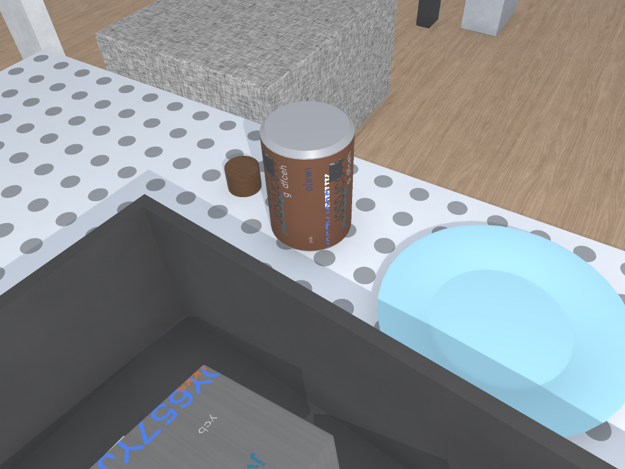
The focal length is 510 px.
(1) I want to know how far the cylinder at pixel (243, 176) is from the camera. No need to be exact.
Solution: The depth is 49 centimetres.
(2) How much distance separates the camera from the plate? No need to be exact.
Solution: Estimated at 40 centimetres.
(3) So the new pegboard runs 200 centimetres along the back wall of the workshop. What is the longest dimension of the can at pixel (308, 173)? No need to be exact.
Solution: Maybe 12 centimetres.
